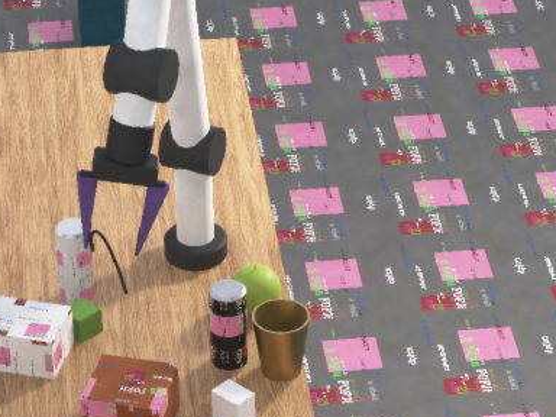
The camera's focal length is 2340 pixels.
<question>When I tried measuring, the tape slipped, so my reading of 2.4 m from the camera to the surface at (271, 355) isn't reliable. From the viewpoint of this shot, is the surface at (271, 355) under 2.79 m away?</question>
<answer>No</answer>
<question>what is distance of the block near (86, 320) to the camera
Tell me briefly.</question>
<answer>It's roughly 3.42 m from the lens.</answer>
